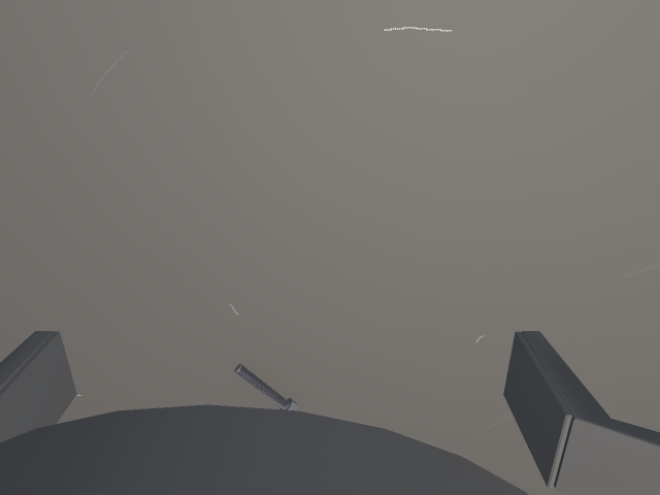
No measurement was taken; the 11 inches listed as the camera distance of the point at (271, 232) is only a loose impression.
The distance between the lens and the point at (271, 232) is 9 inches.
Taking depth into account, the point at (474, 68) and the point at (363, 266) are 4 inches apart.
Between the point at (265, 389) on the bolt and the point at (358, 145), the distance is 6 inches.
